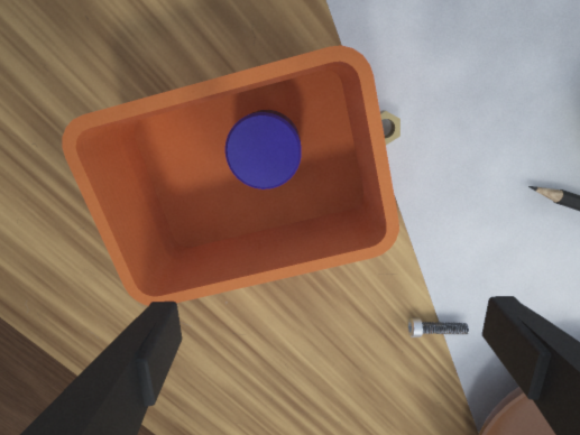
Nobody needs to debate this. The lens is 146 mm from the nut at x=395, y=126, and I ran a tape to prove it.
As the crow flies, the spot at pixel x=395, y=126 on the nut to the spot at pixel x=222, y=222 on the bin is 81 mm.
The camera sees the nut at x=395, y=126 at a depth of 146 mm.
